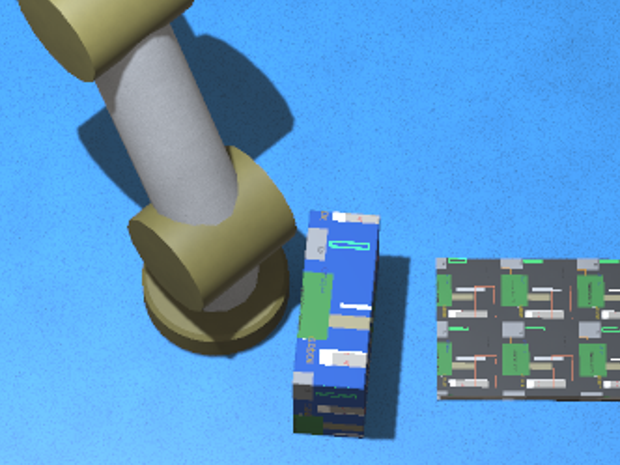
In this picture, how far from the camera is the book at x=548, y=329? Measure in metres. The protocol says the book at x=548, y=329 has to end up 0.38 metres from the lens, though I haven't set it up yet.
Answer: 2.98
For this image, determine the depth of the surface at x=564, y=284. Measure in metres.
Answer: 3
